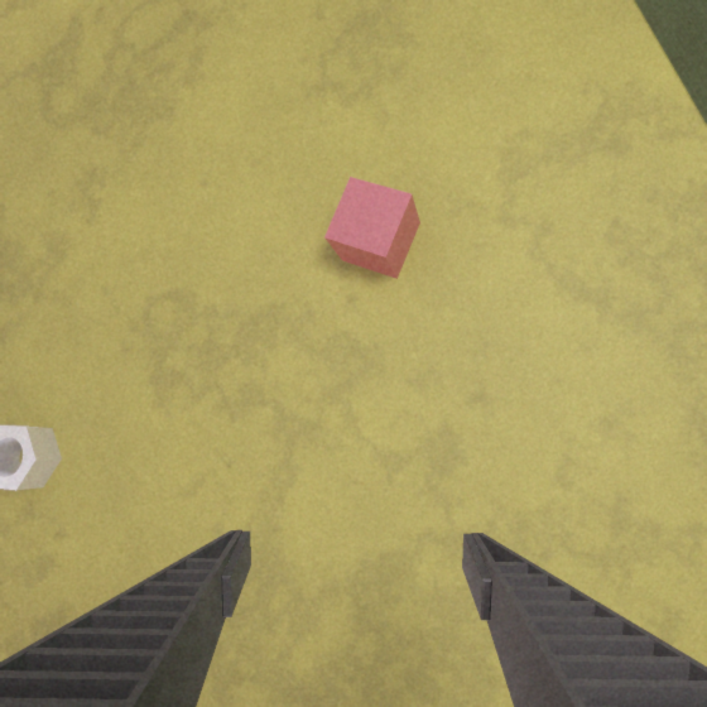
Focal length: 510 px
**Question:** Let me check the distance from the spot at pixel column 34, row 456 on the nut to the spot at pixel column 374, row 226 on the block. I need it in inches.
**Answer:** 9.8 inches.

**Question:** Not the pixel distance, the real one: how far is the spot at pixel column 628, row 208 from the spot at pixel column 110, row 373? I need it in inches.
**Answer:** 12.8 inches.

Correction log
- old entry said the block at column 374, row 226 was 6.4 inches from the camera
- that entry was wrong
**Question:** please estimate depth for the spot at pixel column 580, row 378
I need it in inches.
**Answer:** 10.4 inches.

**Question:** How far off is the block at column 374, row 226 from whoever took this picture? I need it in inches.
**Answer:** 10.5 inches.

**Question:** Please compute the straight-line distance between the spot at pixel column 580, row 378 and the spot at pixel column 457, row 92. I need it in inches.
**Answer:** 7.2 inches.

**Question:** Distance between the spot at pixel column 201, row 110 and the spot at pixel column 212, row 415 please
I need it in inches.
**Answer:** 8.3 inches.

